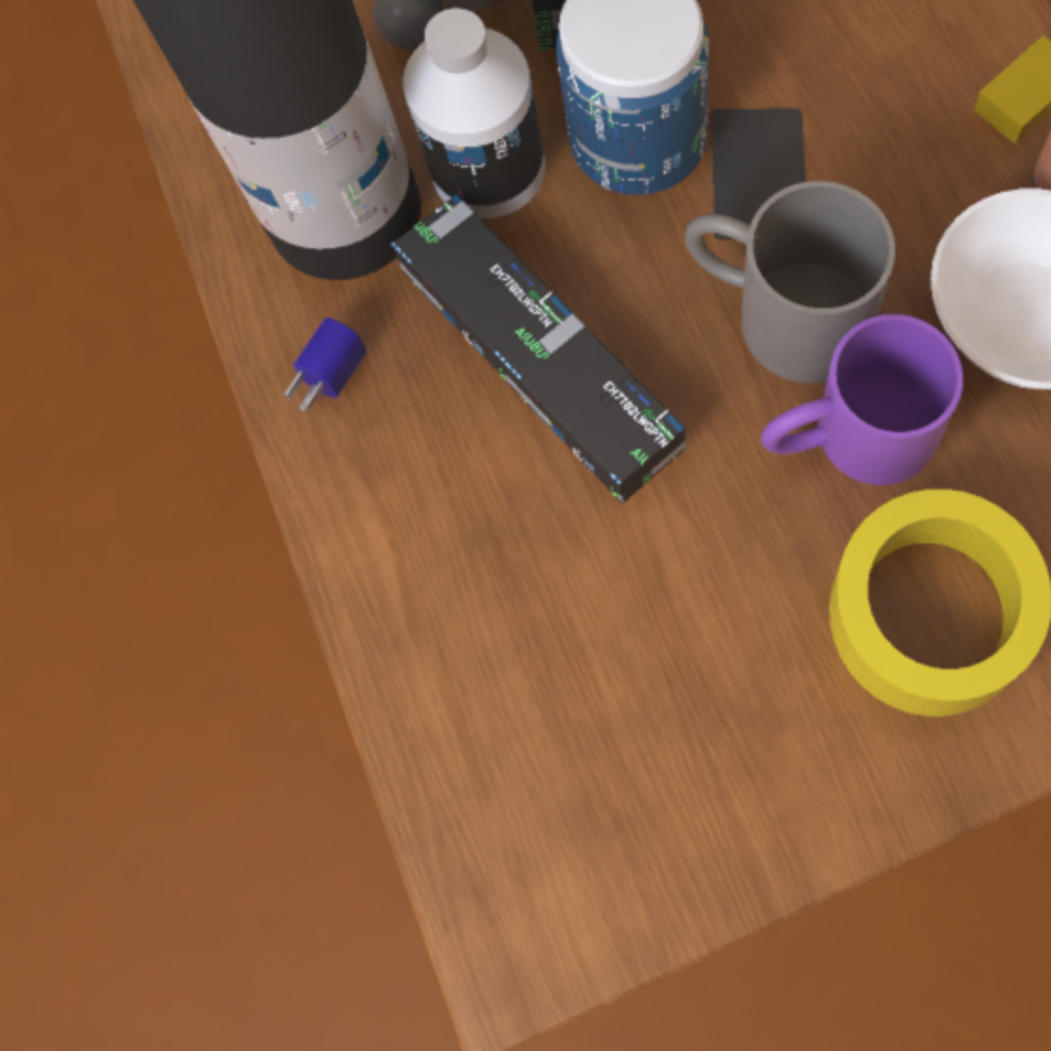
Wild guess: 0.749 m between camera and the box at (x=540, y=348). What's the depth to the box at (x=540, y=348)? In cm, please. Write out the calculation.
Actual span ≈ 5.0 cm
Edges: (504, 379), (572, 314)
Span in the image = √((572 − 504)² + (379 − 314)²) = 94 px
Focal length ≈ 1510 px
Depth = focal length × actual span ÷ span in the image = 1510 × 5.0 ÷ 94 = 80.3 cm
